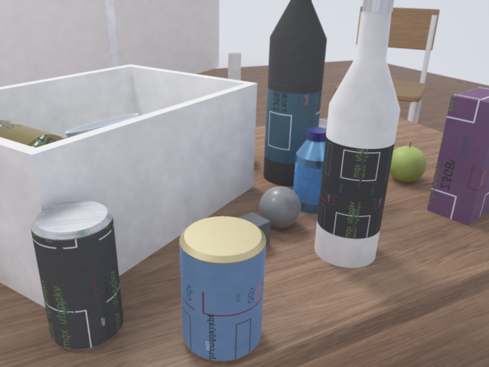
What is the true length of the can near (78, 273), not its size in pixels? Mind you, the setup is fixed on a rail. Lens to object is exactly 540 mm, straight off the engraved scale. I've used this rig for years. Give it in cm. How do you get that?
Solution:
Depth = 54.0 cm (your figure)
Edge pixels: (67, 201), (95, 347)
Apparent size = sqrt((95 - 67)^2 + (347 - 201)^2) = 149 px
Focal length: about 450 px
Actual size = depth * apparent size / focal length = 54.0 * 149 / 450 = 17.9 cm
